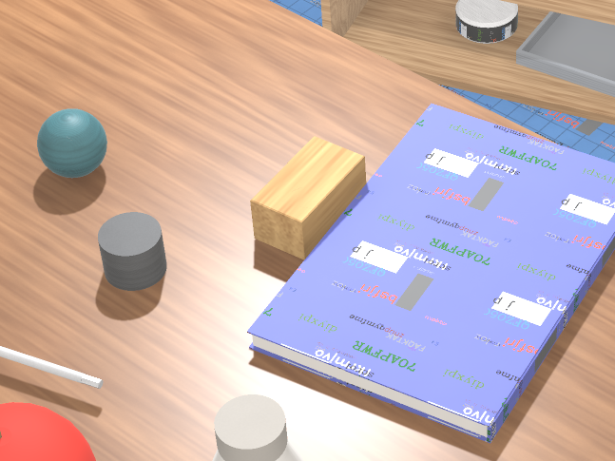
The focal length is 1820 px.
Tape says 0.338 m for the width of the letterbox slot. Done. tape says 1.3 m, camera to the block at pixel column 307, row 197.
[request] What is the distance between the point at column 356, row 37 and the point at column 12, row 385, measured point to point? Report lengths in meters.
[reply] approx. 2.058 m
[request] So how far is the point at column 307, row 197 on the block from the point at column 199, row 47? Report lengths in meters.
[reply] approx. 0.249 m
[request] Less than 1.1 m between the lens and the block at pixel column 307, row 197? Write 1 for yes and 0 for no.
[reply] 0
